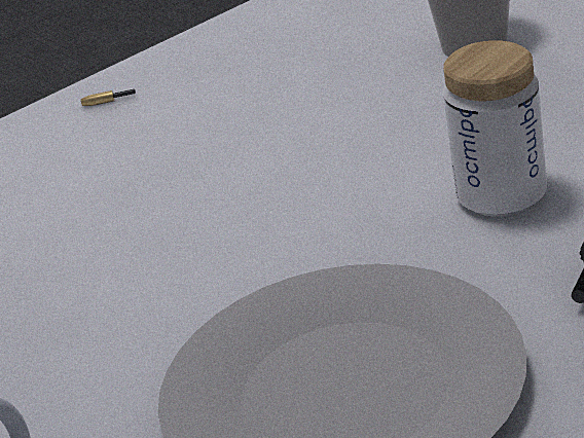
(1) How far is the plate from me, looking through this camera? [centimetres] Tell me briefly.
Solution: Somewhere near 82.8 cm.
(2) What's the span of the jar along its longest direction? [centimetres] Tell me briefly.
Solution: It measures roughly 11.5 cm.
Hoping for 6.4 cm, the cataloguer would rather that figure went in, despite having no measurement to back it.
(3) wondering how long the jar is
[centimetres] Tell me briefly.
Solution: My estimate is 11.5 cm.
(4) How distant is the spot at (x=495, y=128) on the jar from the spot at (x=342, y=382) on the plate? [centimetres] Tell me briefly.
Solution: Estimated: 19.8 cm.
